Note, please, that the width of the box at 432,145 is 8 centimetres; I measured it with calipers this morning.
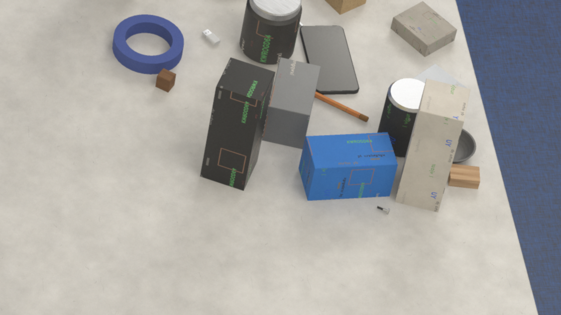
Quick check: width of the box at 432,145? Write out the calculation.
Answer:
Actual size ≈ 8.0 cm (from the question)
No estimate is needed, so the answer is 8.0 cm.
